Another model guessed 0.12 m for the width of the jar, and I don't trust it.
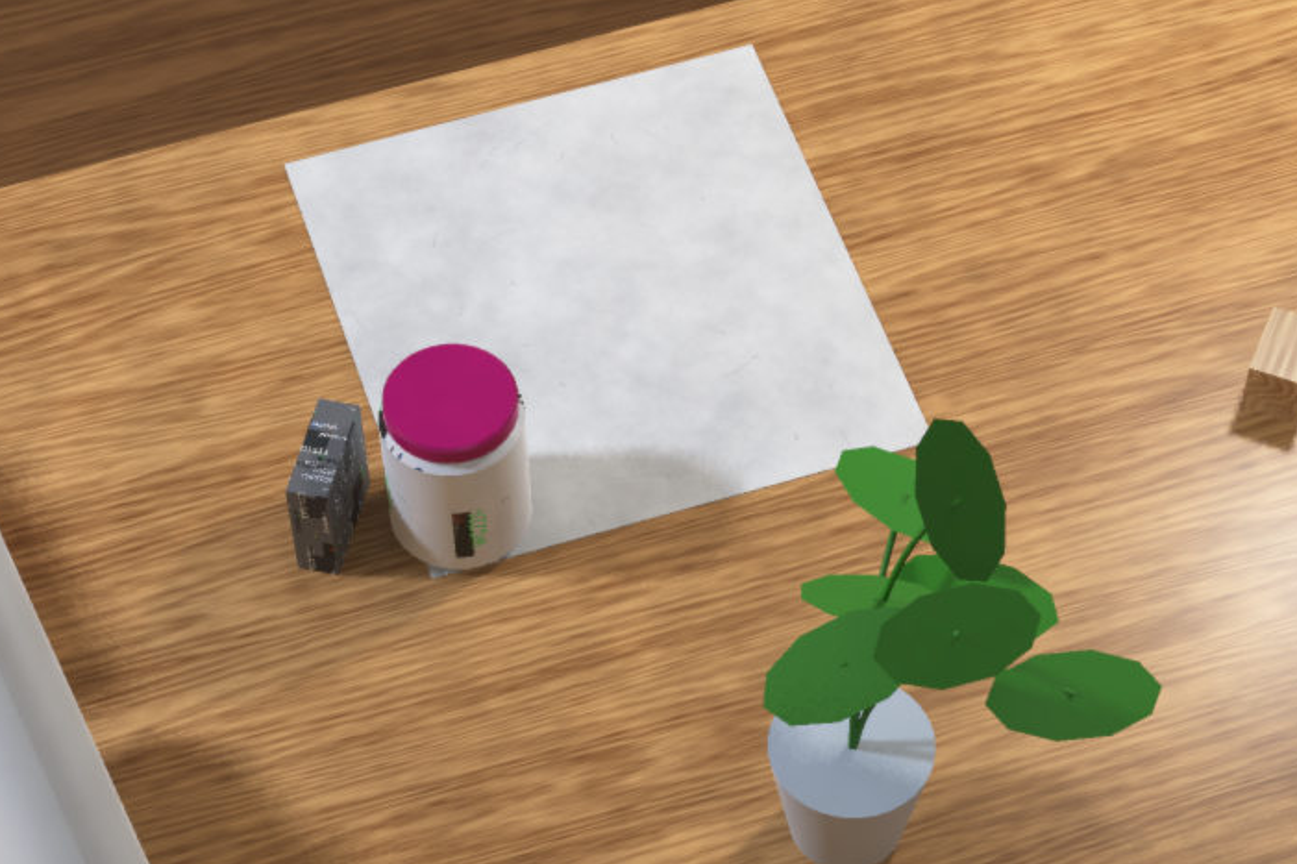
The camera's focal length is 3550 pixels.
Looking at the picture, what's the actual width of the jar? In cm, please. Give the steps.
Depth ~ 210.7 cm
Edge pixels: (383, 462), (527, 450)
Span in the image = sqrt((527 - 383)**2 + (462 - 450)**2) = 144 px
True span = depth * span in the image / focal length = 210.7 * 144 / 3550 = 8.5 cm
